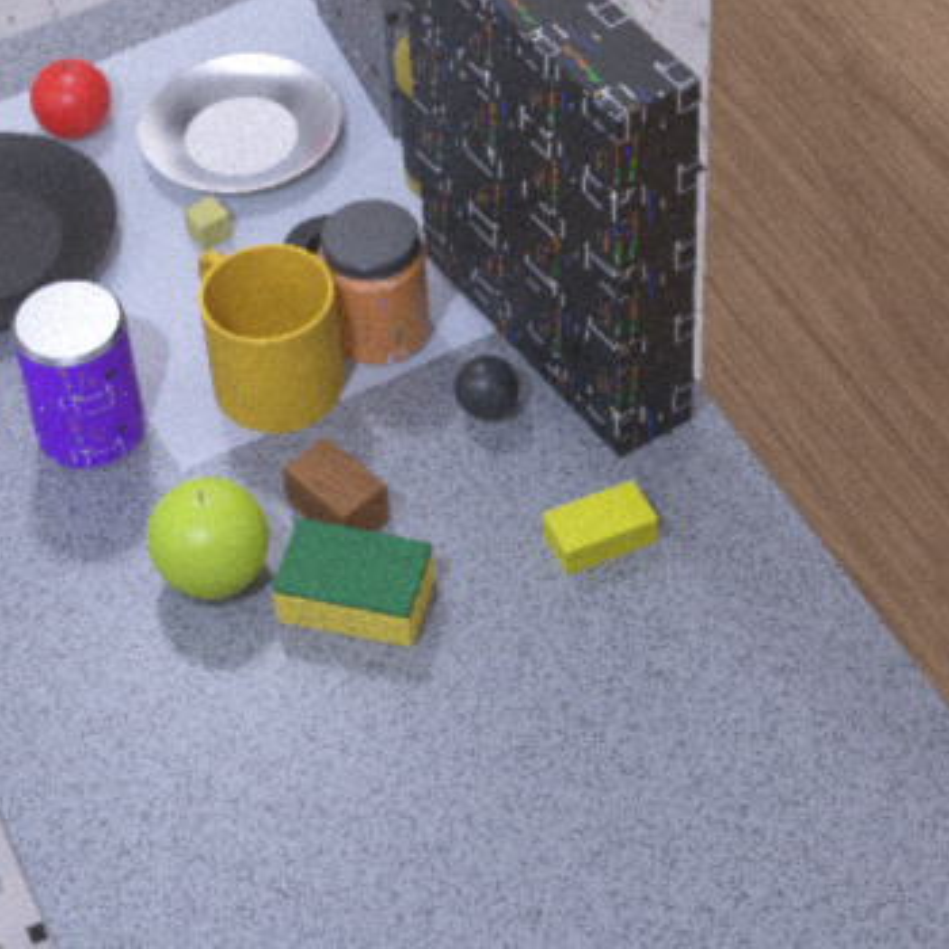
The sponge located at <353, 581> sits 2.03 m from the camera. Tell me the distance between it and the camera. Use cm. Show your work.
Distance from the camera: about 203.0 cm (given)
No estimate is needed, so the answer is 203.0 cm.
